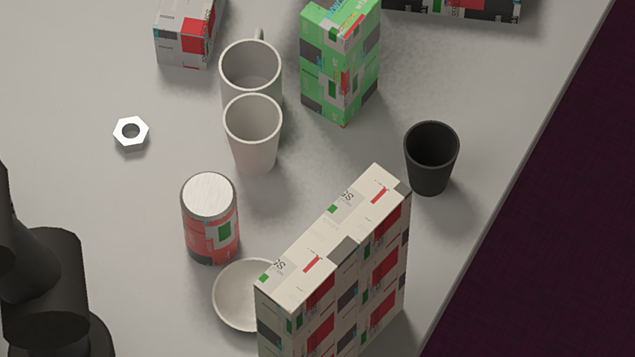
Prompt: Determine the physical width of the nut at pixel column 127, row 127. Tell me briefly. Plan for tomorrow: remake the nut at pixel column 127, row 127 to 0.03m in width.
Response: Just about 0.04m.

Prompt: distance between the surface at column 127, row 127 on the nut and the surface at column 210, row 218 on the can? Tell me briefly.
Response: approx 0.25m

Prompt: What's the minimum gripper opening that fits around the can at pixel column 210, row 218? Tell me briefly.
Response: The can at pixel column 210, row 218: about 0.06m.

